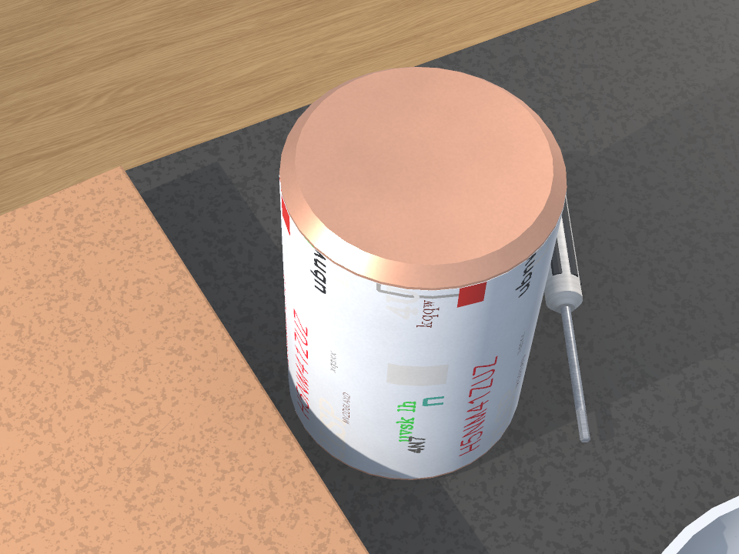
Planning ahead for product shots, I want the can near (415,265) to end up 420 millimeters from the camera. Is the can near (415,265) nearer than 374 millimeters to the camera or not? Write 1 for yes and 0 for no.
1

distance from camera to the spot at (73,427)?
381 millimeters

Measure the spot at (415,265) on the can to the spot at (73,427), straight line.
123 millimeters

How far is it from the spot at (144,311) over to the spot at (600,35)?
225 millimeters

